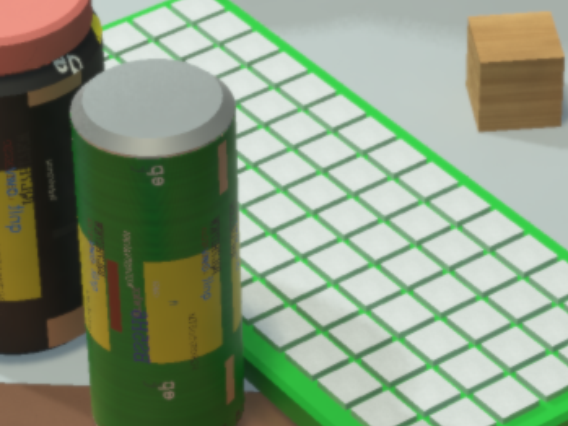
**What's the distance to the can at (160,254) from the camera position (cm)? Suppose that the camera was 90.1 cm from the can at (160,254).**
90.1 cm.

